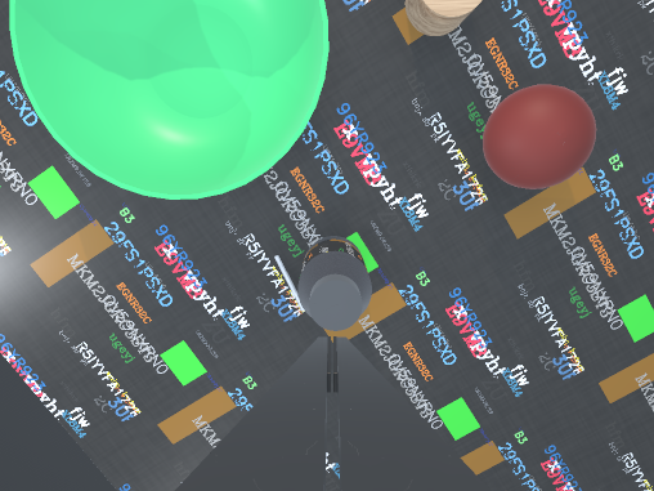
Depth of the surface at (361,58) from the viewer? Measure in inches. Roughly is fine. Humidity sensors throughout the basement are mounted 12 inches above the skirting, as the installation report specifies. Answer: 12
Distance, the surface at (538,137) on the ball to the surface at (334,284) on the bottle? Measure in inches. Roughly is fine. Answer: 6
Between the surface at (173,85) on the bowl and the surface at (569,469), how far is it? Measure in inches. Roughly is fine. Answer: 18
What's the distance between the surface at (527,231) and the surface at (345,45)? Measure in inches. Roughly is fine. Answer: 8
